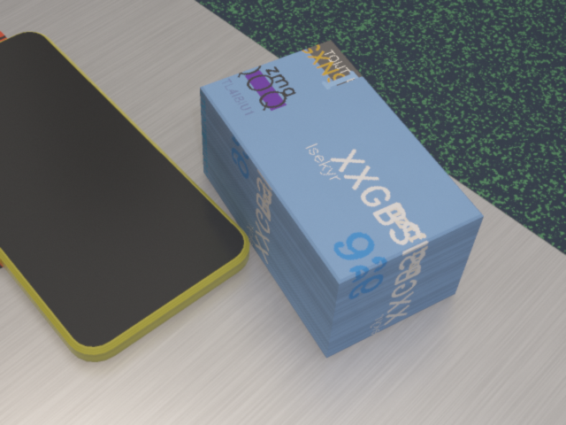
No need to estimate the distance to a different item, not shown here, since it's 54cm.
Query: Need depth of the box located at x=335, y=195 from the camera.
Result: ~27.4cm.
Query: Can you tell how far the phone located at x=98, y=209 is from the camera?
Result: ~31.4cm.
